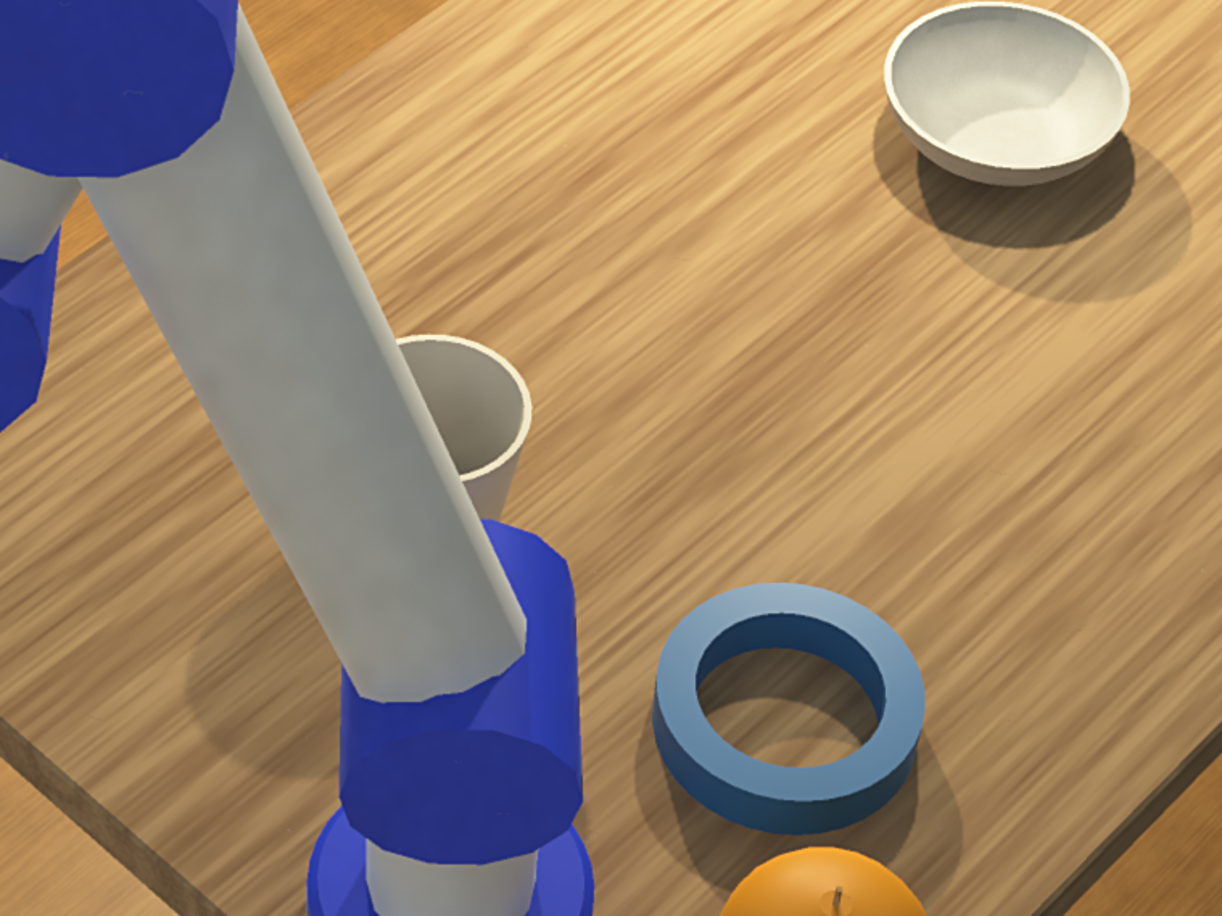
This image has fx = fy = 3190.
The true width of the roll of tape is 11 cm.
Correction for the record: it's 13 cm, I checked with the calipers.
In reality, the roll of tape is 13 cm wide.
